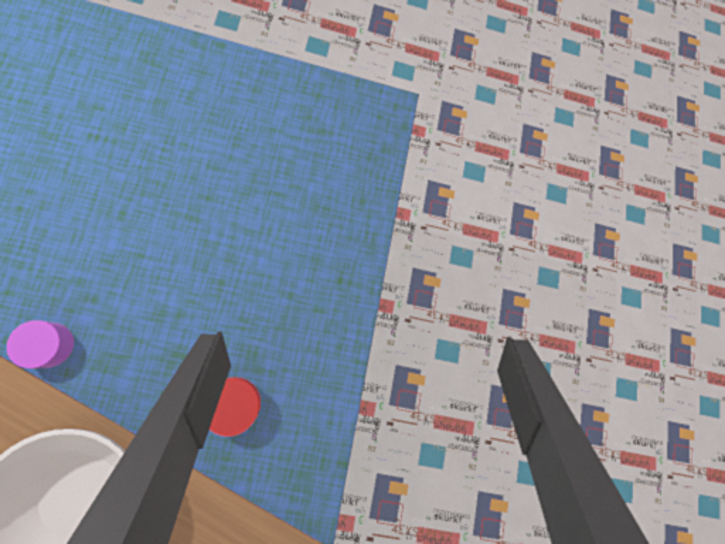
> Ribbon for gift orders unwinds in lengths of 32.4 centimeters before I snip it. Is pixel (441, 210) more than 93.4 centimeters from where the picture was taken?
Yes
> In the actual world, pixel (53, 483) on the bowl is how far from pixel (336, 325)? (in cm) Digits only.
23.9
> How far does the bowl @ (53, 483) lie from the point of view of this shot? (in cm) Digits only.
30.6
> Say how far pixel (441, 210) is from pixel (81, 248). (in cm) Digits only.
118.2
